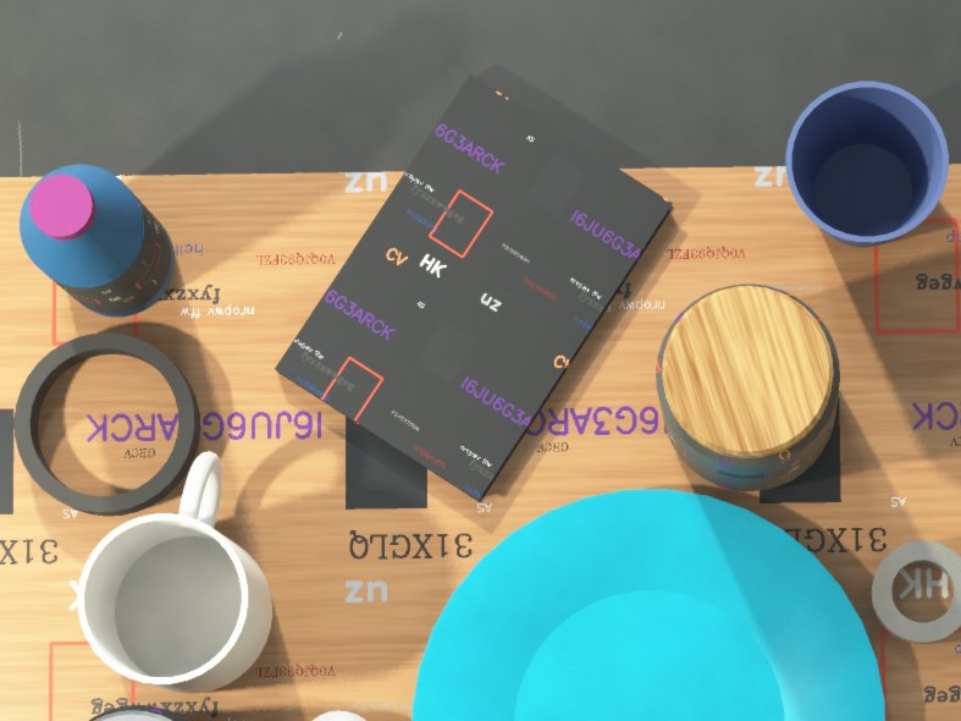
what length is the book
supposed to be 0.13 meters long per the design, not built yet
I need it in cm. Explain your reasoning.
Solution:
Depth ≈ 223.1 cm
Opposite edges: (377, 436), (571, 139)
Span in pixels = √((571 − 377)² + (436 − 139)²) = 355 px
Focal length ≈ 4320 px
Actual span = depth × span in pixels ÷ focal length = 223.1 × 355 ÷ 4320 = 18.3 cm
